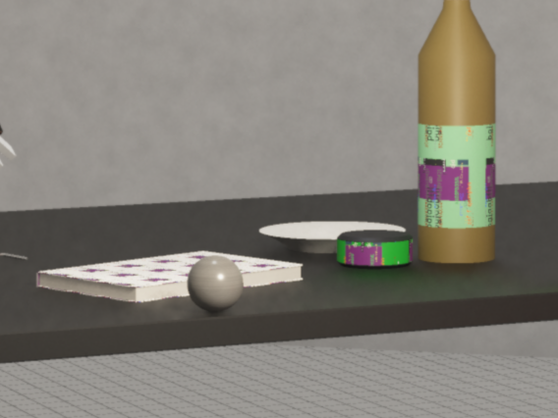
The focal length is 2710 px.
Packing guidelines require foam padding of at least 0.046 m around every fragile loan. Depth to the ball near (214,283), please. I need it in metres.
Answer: Roughly 2.68 m from the viewpoint.
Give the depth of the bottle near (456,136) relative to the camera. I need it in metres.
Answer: 3.04 m, roughly.
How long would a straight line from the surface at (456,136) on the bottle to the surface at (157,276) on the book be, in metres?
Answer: Close to 0.41 m.
